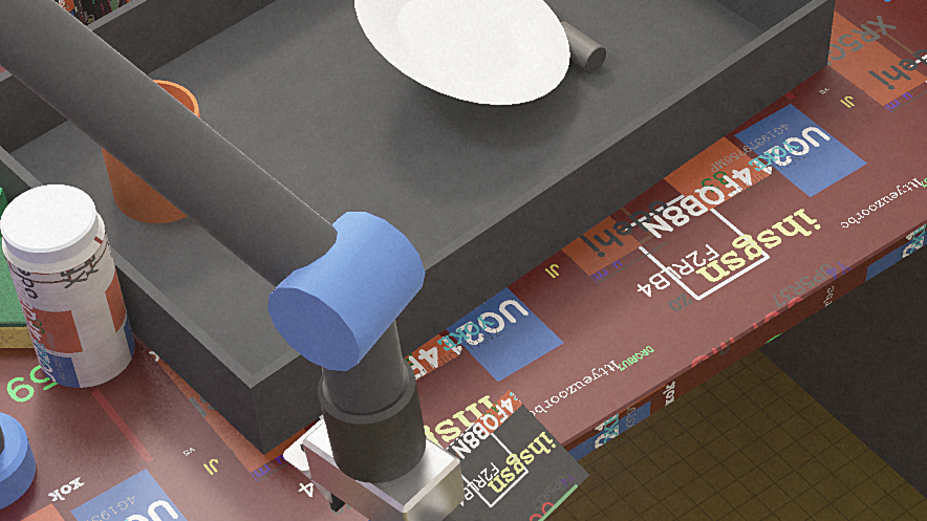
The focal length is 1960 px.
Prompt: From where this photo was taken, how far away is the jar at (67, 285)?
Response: Approx. 1.36 m

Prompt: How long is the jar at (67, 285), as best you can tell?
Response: Approx. 0.16 m

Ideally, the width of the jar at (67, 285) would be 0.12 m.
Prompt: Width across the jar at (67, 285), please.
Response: Approx. 0.07 m

